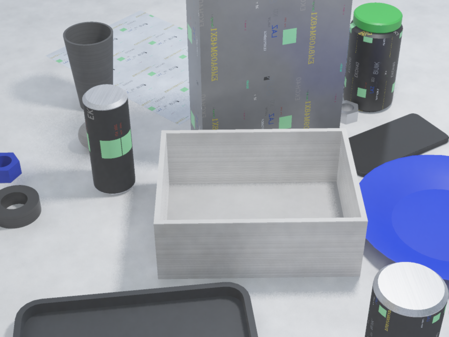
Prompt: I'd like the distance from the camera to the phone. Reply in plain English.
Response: The camera depth at the phone is 107 cm.

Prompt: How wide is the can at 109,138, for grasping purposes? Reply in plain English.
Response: The span of the can at 109,138 from edge to edge is 5 cm.

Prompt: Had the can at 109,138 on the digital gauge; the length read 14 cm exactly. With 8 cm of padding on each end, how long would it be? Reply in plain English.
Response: Going by the figure you gave, it's 30 cm.

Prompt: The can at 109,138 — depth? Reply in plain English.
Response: The range from the camera to the can at 109,138 is 95 cm.

